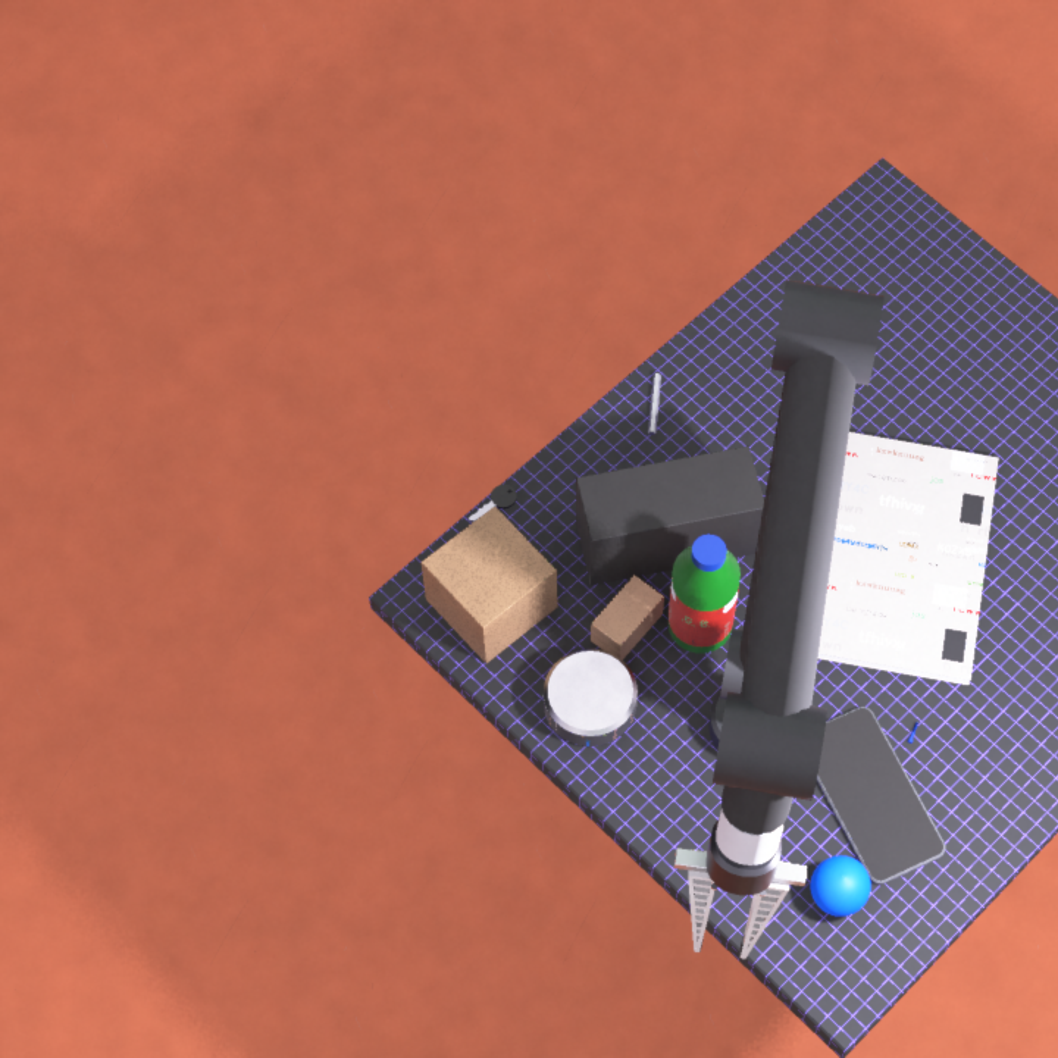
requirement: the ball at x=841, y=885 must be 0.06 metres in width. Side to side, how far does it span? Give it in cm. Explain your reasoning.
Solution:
Depth ≈ 197.7 cm
Opposite edges: (811, 886), (870, 886)
Span in pixels = 870 - 811 = 59 px
Focal length ≈ 2280 px
Actual span = depth * span in pixels / focal length = 197.7 * 59 / 2280 = 5.1 cm
